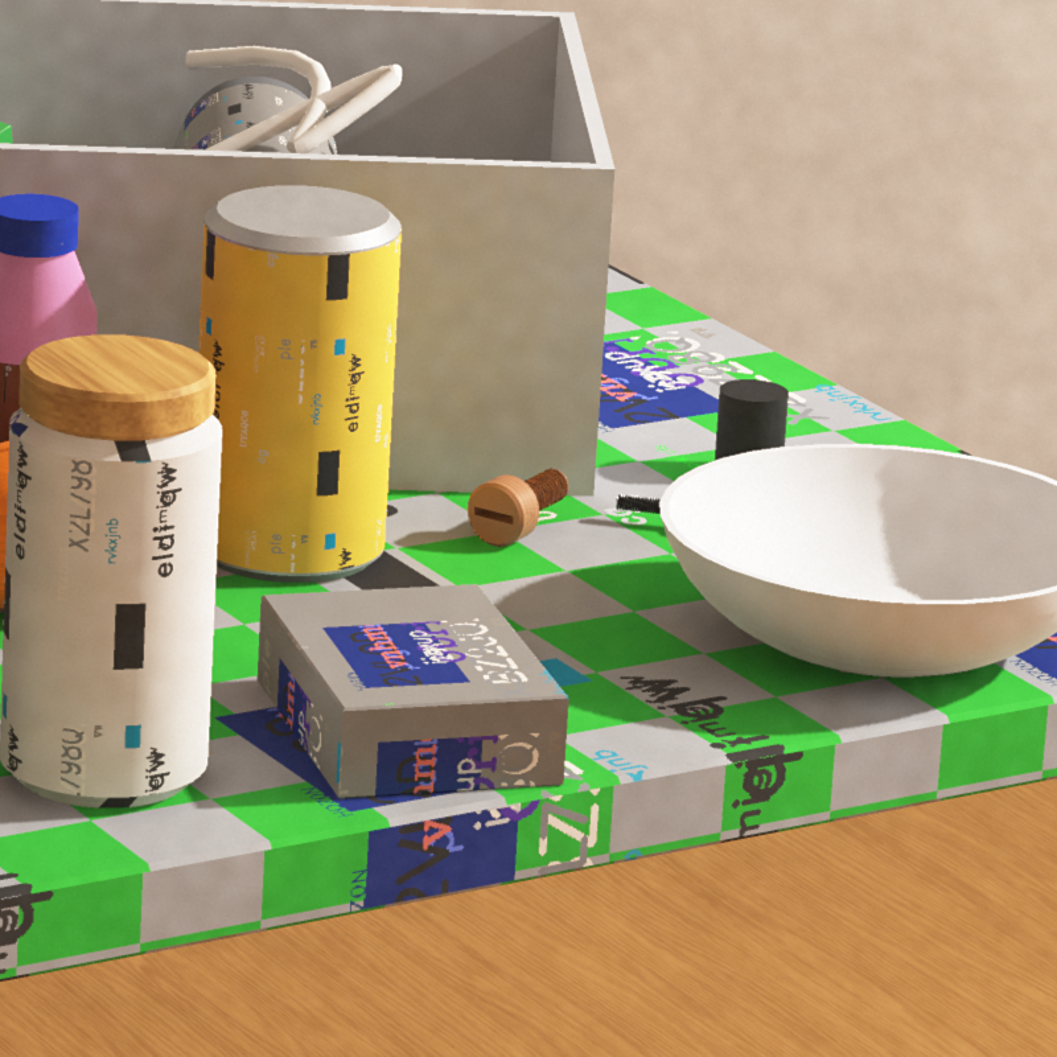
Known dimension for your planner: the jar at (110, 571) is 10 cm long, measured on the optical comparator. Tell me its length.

That's given as 10 cm.

